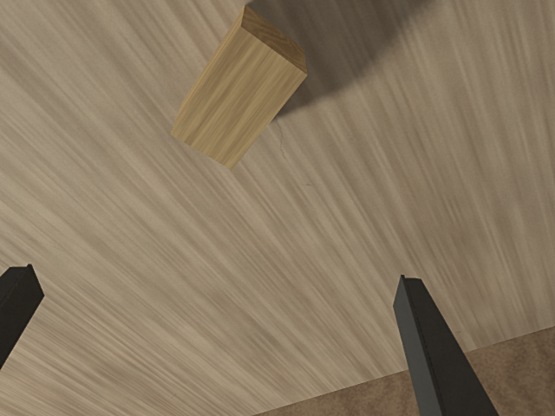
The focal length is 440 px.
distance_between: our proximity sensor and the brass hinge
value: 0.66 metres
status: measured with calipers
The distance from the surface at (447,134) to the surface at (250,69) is 0.102 metres.
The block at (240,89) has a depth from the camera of 0.161 metres.
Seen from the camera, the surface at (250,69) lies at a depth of 0.156 metres.
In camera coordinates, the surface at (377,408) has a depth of 0.319 metres.
